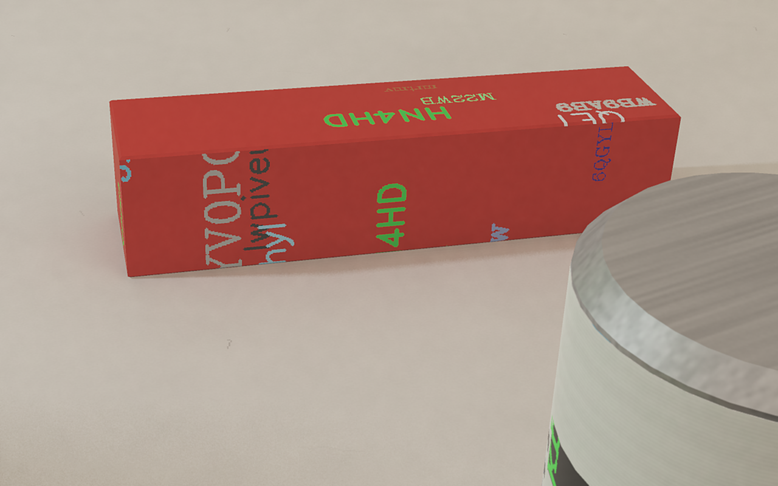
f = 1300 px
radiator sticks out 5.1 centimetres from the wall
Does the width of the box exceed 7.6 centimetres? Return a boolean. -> false
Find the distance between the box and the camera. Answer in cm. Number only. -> 40.8
